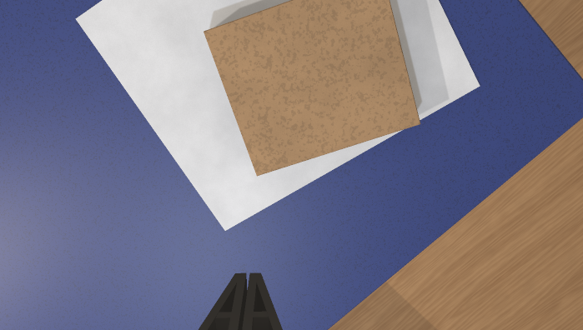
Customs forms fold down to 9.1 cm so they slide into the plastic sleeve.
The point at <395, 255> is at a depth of 45.3 cm.
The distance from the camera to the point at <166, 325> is 47.3 cm.
